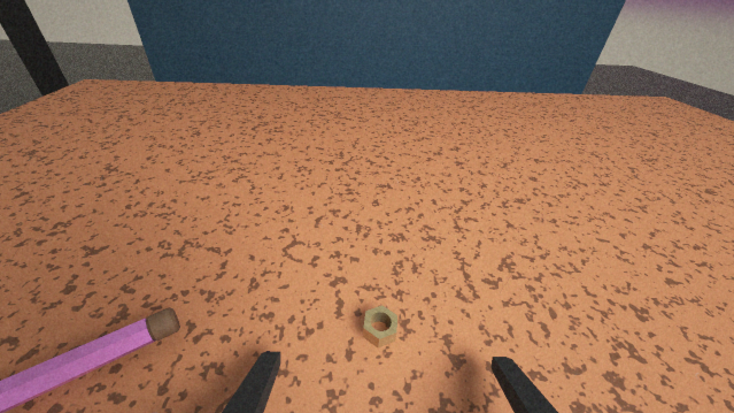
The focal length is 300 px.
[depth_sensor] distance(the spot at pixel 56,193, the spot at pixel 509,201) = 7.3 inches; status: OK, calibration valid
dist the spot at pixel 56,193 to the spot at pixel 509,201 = 7.3 inches.
